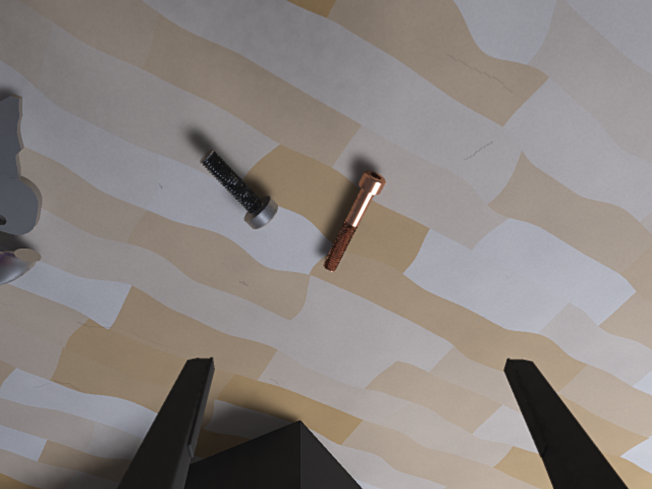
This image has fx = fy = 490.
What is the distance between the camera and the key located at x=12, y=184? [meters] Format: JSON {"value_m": 0.151}
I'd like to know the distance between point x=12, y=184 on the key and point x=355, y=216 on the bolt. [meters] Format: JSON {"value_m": 0.108}
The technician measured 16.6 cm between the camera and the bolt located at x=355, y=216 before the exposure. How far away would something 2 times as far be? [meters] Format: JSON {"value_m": 0.332}
